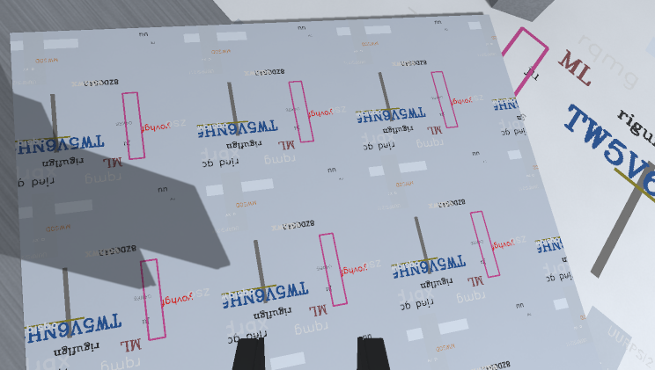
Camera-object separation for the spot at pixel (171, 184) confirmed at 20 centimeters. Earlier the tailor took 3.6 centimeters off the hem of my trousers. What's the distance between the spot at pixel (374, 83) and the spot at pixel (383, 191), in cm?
approximately 5 centimeters
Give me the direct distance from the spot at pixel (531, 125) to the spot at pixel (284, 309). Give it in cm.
approximately 14 centimeters
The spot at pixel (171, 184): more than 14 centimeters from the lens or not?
yep
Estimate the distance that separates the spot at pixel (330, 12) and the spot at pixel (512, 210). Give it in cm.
approximately 12 centimeters
